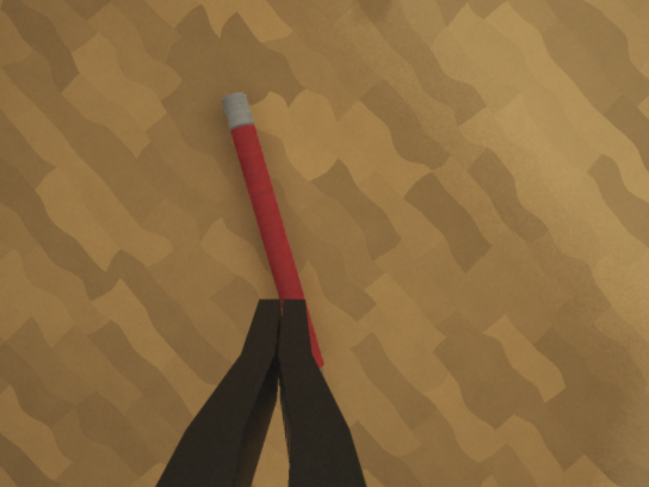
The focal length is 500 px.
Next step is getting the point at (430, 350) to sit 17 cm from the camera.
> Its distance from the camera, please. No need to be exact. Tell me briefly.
Estimated at 23 cm.
